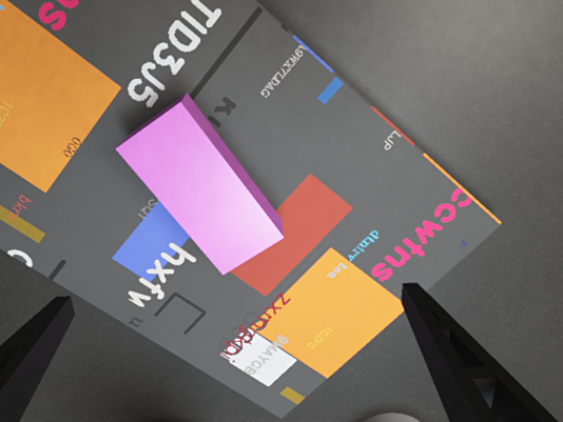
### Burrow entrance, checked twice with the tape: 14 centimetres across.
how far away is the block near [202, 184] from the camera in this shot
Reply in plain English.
Roughly 18.3 centimetres from the viewpoint.

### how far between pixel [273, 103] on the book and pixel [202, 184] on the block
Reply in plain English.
Roughly 4.3 centimetres.

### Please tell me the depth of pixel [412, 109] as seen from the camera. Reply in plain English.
Somewhere near 20.3 centimetres.

